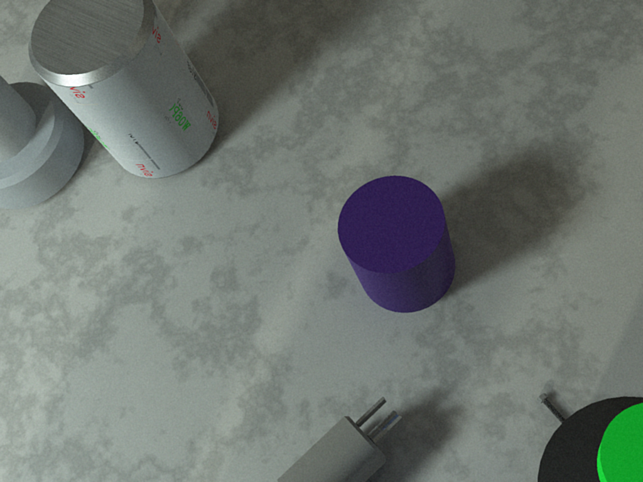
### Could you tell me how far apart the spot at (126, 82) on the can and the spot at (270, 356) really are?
16.8 centimeters

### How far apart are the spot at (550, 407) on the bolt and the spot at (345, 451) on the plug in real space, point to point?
10.6 centimeters

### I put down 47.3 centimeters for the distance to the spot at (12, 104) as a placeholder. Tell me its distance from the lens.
50.3 centimeters

